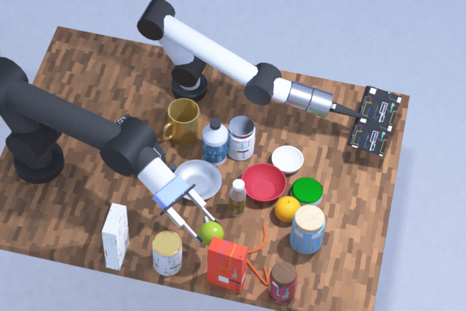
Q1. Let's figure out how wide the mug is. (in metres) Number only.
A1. 0.09

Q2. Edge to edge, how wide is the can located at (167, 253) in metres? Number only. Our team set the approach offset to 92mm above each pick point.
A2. 0.07

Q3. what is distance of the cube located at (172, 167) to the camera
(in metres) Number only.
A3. 2.88

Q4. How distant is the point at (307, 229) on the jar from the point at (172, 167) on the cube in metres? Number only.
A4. 0.44

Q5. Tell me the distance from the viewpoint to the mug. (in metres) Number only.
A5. 2.99

